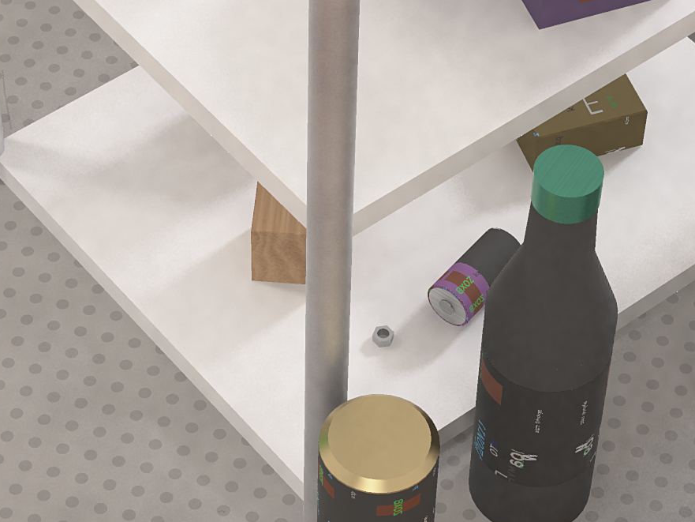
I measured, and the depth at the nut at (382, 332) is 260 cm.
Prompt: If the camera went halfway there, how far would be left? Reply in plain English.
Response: Going by the figure you gave, it's 130 cm.

